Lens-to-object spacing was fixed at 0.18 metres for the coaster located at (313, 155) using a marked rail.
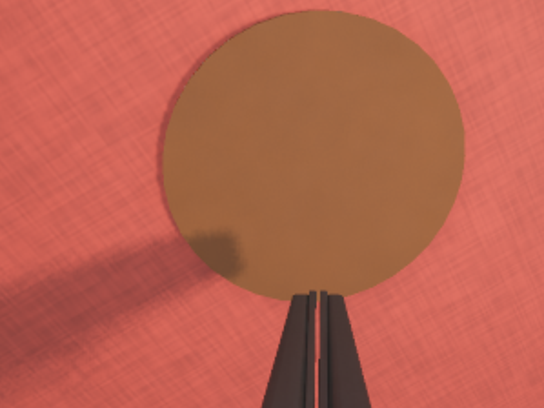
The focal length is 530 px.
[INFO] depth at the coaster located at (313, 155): 0.18 metres
